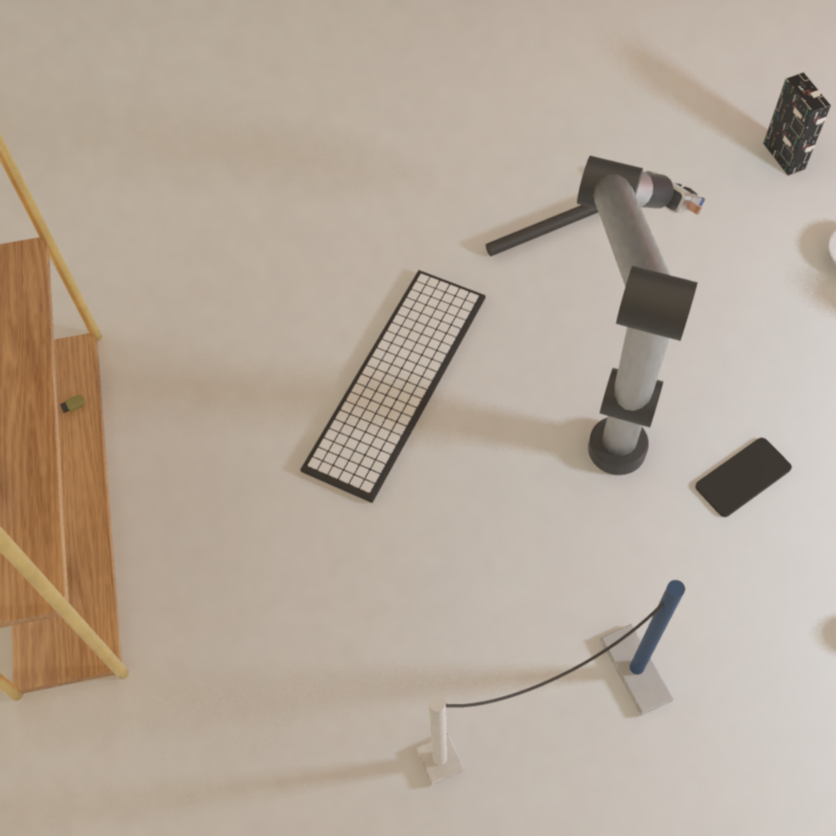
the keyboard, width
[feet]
0.4 feet
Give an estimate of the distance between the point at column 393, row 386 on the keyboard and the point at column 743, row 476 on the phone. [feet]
1.9 feet
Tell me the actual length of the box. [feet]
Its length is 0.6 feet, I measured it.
0.6 feet
